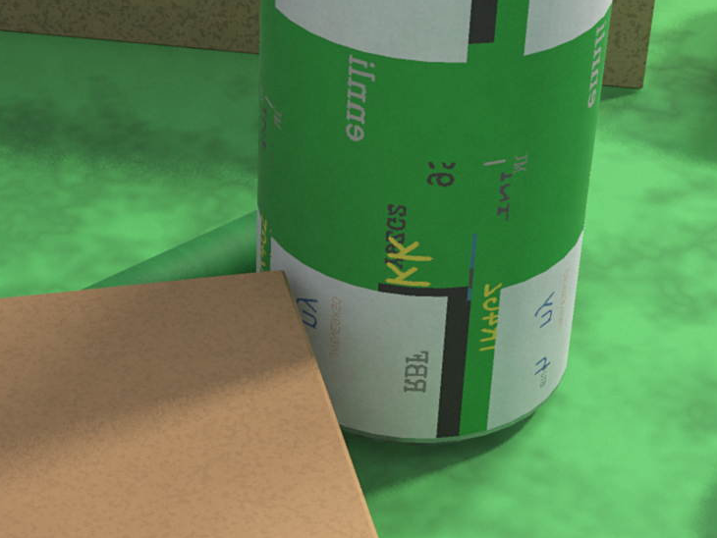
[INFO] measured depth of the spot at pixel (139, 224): 15 in
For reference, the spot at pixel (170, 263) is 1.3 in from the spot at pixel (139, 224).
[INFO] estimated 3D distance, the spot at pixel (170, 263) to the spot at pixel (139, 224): 1.3 in
